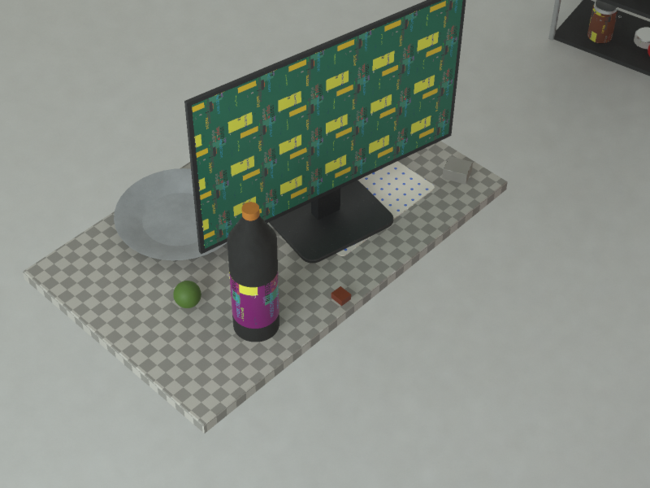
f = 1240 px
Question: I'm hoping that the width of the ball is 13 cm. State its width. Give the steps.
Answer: Depth ≈ 235.3 cm
Edge pixels: (177, 303), (196, 285)
Size in the image = sqrt((196 - 177)^2 + (303 - 285)^2) = 26 px
Physical size = depth * size in the image / focal length = 235.3 * 26 / 1240 = 4.9 cm
